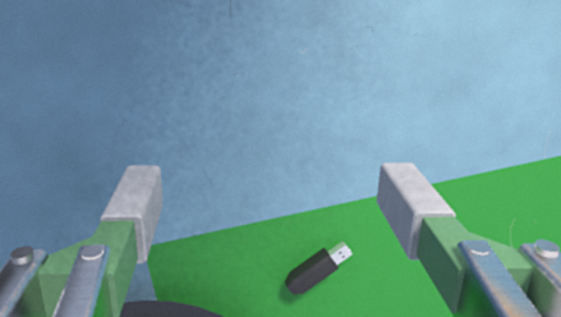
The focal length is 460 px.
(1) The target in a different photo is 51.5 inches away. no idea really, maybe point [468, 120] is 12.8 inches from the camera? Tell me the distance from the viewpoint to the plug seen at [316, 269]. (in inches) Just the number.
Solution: 11.3
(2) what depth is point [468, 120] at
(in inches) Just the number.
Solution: 11.5
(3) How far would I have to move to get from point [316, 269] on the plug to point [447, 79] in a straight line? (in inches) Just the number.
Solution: 5.5
